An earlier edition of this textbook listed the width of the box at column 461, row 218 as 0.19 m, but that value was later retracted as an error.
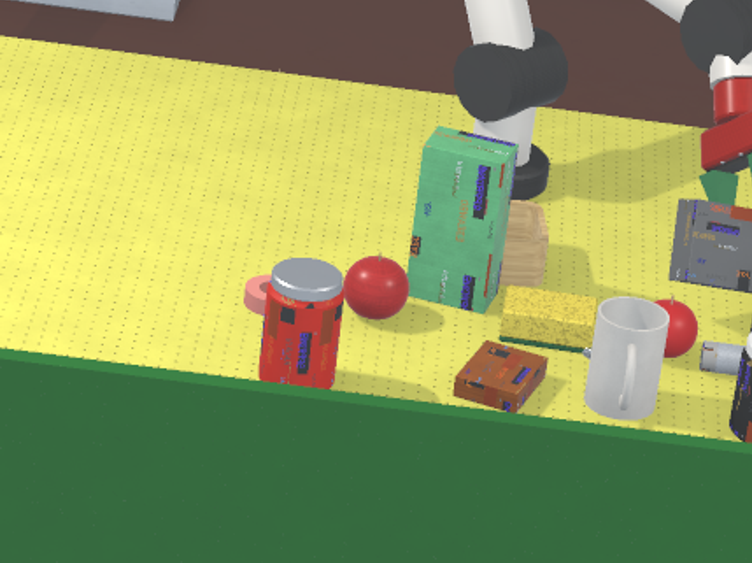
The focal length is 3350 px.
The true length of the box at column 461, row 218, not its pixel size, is 0.19 m.
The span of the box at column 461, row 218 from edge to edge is 0.1 m.
